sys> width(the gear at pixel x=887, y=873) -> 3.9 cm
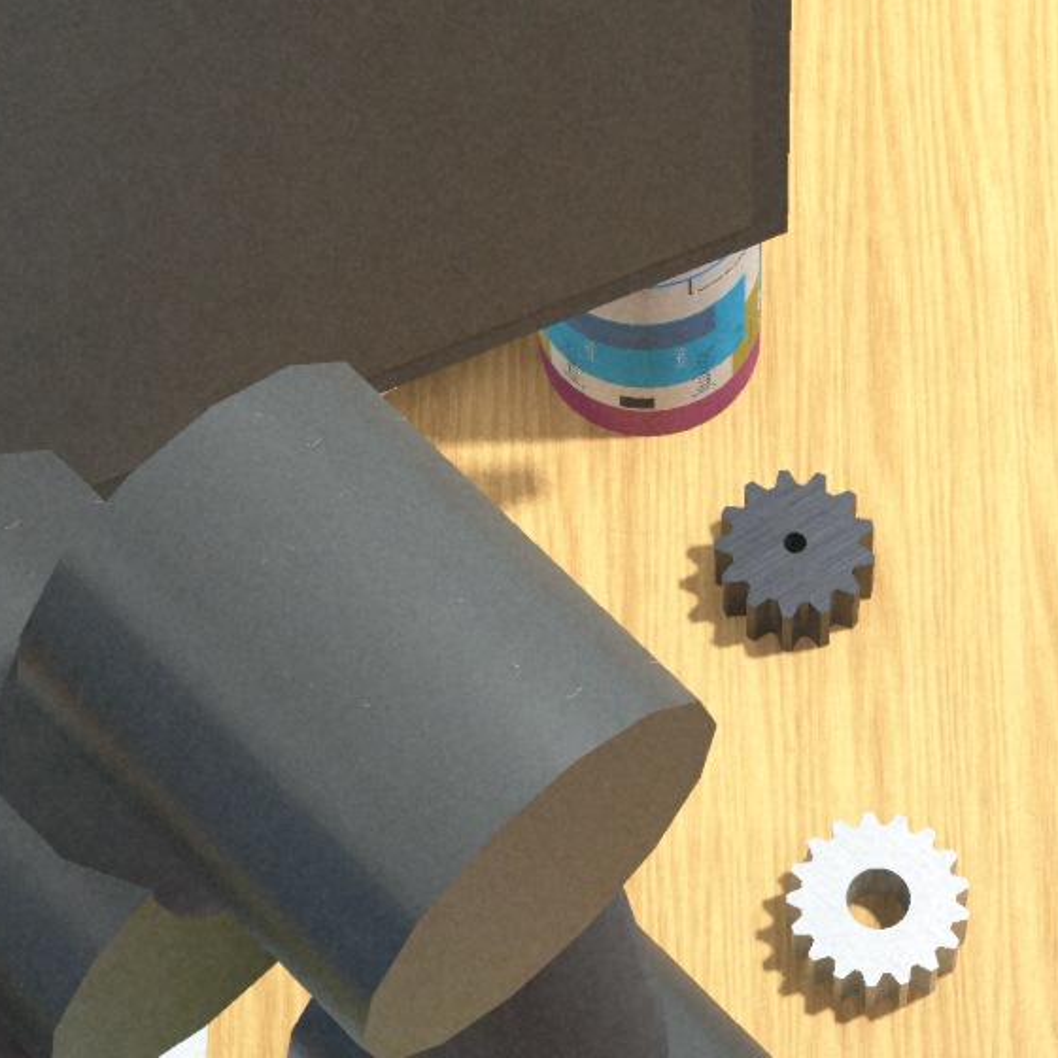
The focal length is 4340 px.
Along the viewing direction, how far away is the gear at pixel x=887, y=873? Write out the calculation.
Physical span = 3.9 cm (given)
Edges: (786, 911), (968, 911)
Span in pixels = 968 - 786 = 182 px
Distance from the camera = focal length * physical span / span in pixels = 4340 * 3.9 / 182 = 93.0 cm
